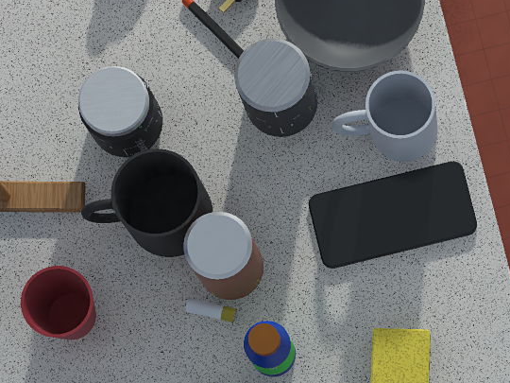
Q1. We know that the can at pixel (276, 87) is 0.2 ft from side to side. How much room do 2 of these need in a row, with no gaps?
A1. It works out to 0.4 ft.

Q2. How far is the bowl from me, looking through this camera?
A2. It's 6.9 ft away.

